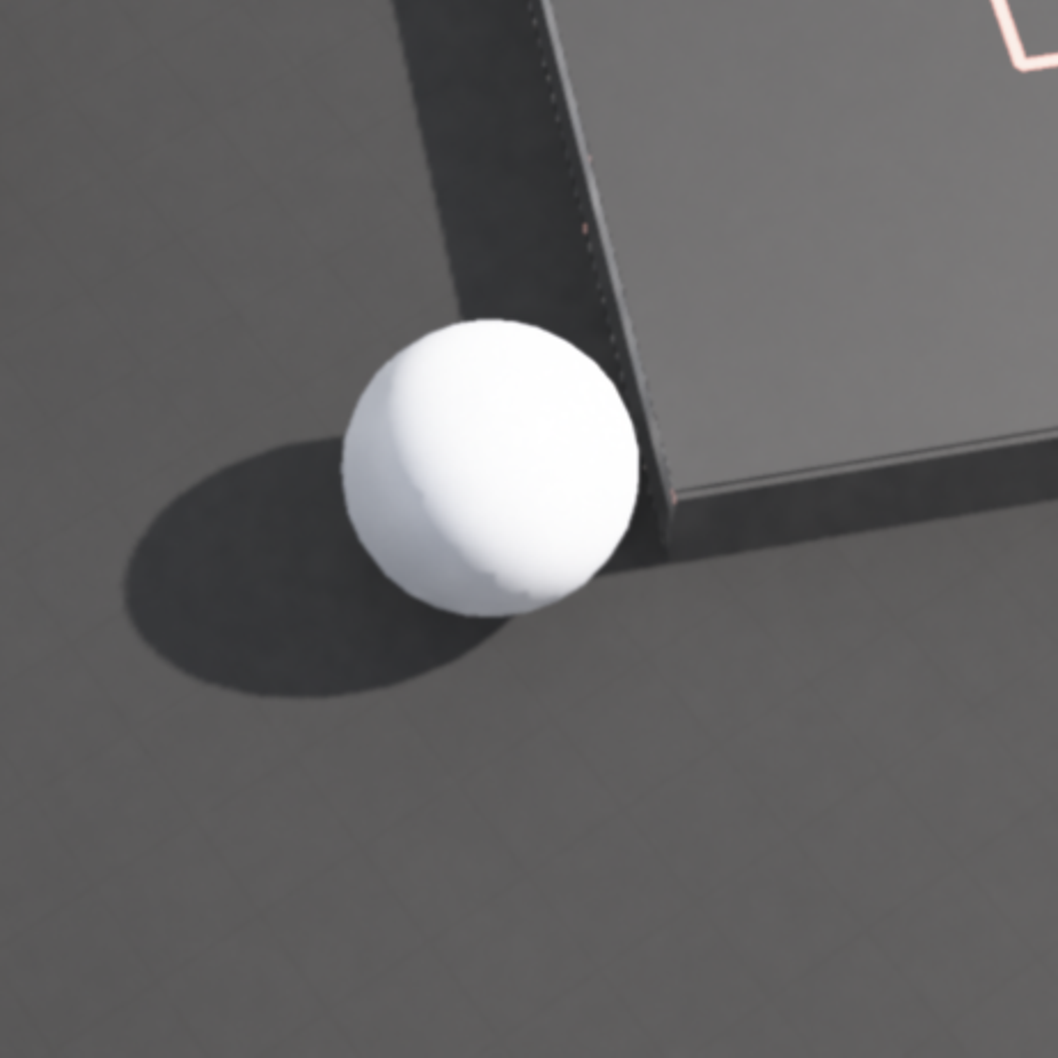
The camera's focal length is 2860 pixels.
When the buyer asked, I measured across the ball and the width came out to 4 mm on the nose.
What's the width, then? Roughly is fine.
That 4 mm doesn't fit this picture. I'd estimate 4 centimeters.
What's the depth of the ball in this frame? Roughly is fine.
about 37 centimeters
